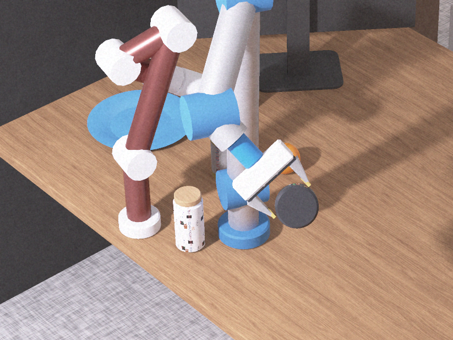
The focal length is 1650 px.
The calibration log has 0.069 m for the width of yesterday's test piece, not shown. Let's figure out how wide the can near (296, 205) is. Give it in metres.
0.08 m
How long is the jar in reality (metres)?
0.15 m
